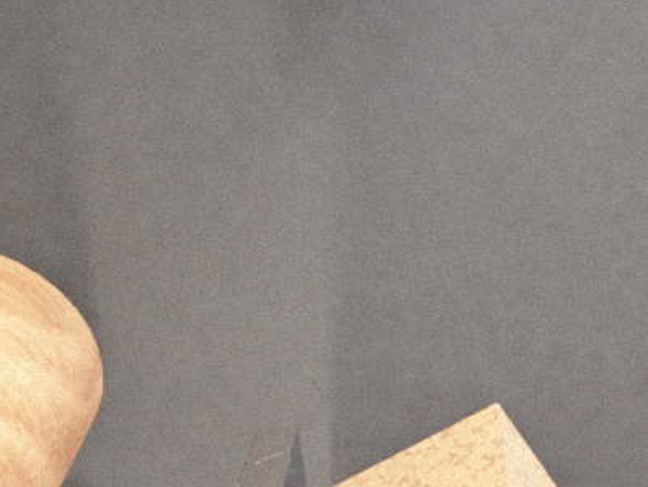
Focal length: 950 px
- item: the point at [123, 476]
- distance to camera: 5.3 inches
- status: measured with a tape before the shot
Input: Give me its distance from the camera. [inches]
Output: 5.3
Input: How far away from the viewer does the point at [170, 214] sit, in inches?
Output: 4.6
